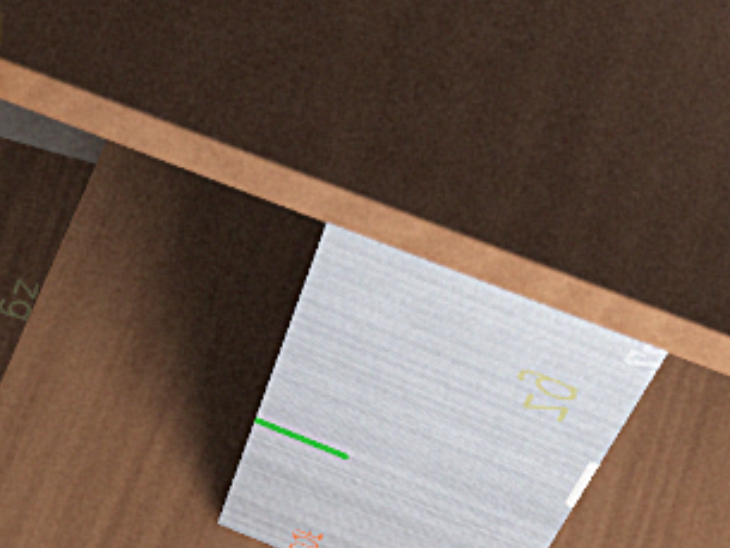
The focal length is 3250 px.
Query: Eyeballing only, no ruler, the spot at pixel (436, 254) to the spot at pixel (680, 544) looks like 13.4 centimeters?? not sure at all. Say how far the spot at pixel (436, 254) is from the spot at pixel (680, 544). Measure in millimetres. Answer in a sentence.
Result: The straight-line distance between the spot at pixel (436, 254) and the spot at pixel (680, 544) is 293 millimetres.
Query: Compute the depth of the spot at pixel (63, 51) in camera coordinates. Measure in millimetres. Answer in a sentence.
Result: The spot at pixel (63, 51) is at a depth of 344 millimetres.
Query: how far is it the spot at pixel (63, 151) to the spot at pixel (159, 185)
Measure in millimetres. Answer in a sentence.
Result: The vector from the spot at pixel (63, 151) to the spot at pixel (159, 185) has a length of 317 millimetres.
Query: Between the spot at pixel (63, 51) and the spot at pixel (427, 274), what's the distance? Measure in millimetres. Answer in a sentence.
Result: Between the spot at pixel (63, 51) and the spot at pixel (427, 274), the distance is 169 millimetres.
